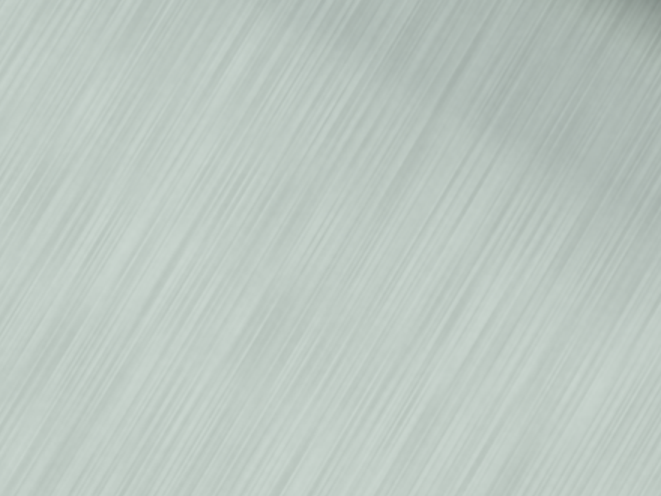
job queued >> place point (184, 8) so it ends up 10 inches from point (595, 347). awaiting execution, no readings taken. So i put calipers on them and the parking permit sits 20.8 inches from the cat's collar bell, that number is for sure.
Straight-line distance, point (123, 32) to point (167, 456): 2.2 inches.
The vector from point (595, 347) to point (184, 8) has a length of 2.7 inches.
